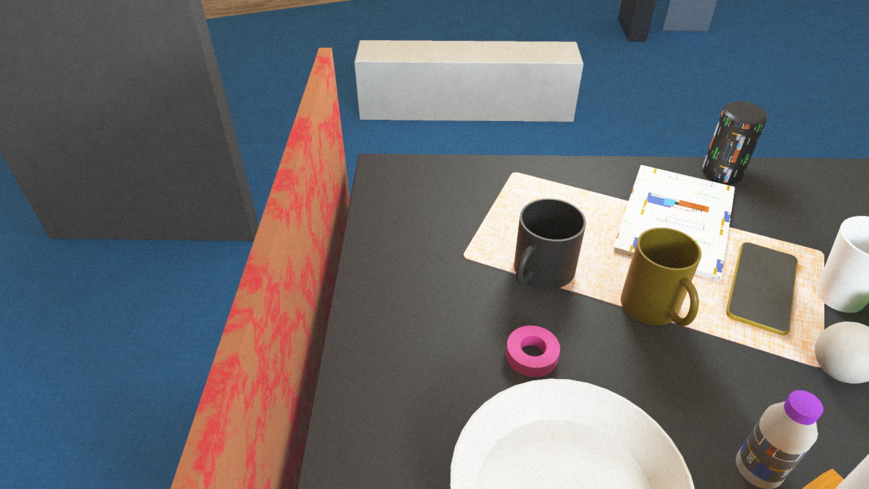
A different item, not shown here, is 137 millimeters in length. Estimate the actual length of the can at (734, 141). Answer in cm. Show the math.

Depth ≈ 100.9 cm
Endpoints: (719, 182), (749, 102)
Size in the image = sqrt((749 - 719)^2 + (182 - 102)^2) = 85 px
Focal length ≈ 630 px
Actual size = depth * size in the image / focal length = 100.9 * 85 / 630 = 13.6 cm
